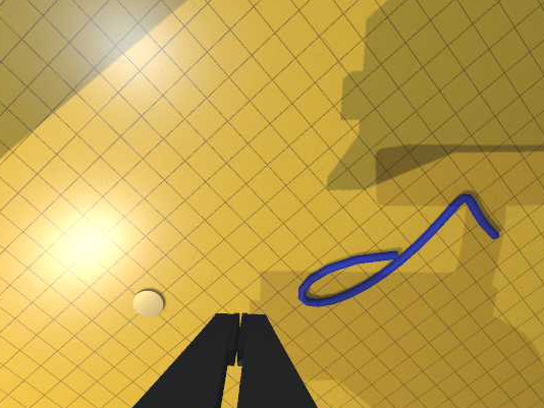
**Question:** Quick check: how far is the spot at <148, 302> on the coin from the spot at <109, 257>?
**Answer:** 1.4 inches

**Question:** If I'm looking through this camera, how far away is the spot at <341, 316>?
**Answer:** Roughly 8.8 inches from the viewpoint.

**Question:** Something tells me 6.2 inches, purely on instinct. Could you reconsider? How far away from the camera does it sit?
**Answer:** The camera is 8.8 inches from the spot at <341, 316>.

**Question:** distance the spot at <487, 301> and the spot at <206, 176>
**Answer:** Looks like 7.6 inches.

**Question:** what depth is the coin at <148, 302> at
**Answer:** The camera is 8.4 inches from the coin at <148, 302>.

